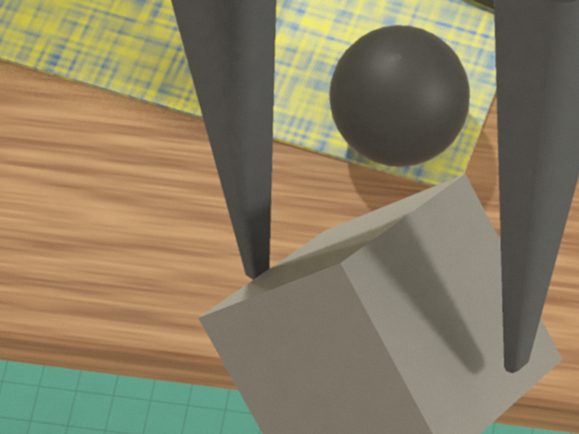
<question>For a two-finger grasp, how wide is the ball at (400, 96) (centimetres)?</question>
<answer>5.5 centimetres</answer>
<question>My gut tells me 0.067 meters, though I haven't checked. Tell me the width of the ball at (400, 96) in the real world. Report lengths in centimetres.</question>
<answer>5.5 centimetres</answer>
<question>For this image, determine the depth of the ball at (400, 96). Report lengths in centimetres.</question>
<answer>74.1 centimetres</answer>
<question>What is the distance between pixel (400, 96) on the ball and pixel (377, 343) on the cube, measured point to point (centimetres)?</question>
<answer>33.6 centimetres</answer>
